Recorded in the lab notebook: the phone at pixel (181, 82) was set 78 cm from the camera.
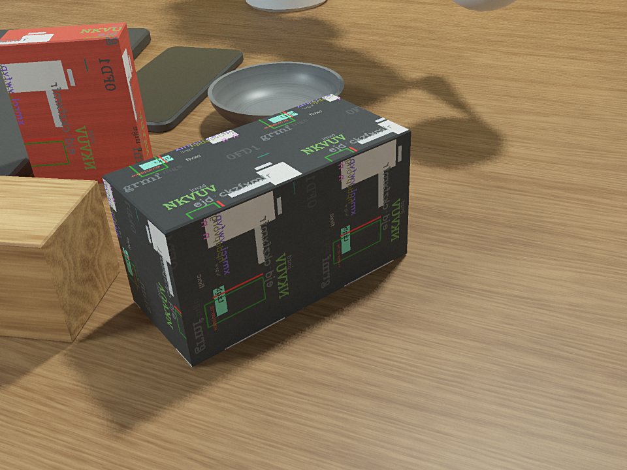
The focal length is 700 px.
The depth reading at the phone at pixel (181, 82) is 78 cm.
